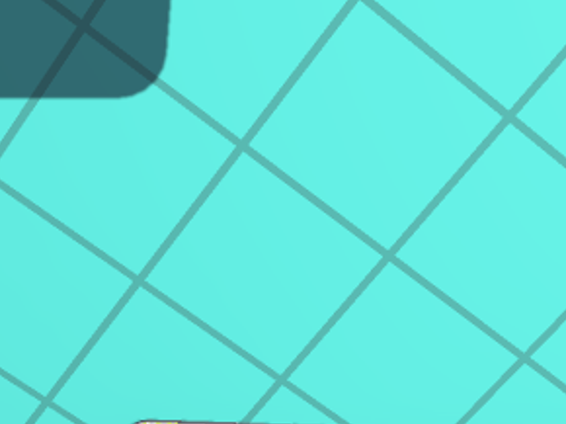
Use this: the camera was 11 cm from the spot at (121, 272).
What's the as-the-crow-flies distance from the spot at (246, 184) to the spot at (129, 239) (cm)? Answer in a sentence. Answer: A string stretched from the spot at (246, 184) to the spot at (129, 239) would measure 1.5 cm.
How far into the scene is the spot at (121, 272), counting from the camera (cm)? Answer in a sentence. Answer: The z-distance from the camera to the spot at (121, 272) is 11 cm.
